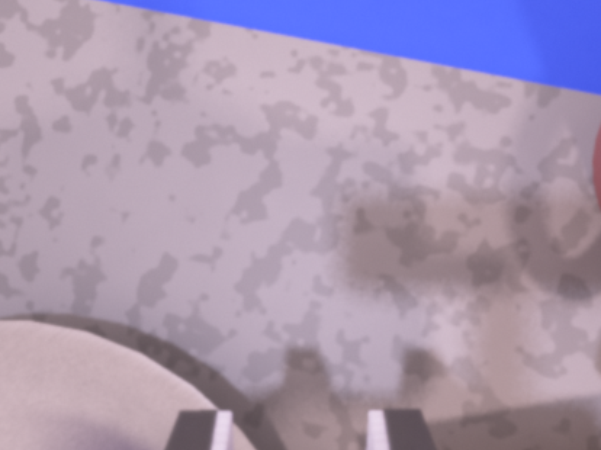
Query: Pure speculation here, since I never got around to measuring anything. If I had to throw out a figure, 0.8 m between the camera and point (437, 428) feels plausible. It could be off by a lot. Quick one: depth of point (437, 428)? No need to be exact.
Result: 0.17 m
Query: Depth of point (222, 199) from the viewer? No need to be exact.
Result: 0.19 m
